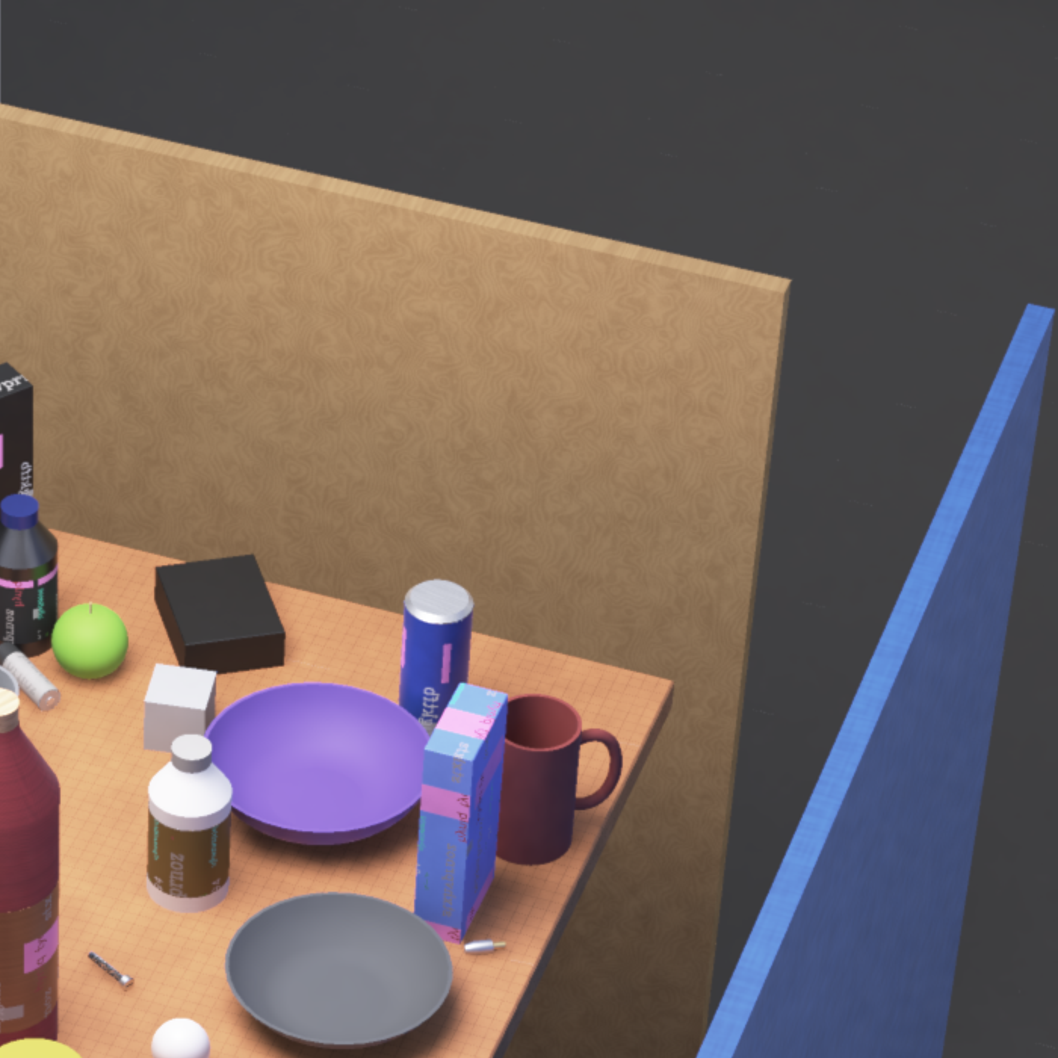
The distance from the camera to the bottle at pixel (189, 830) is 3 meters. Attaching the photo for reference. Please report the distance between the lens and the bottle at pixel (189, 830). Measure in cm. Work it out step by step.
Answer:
Depth = 300.0 cm (your figure)
Answer: 300.0 cm
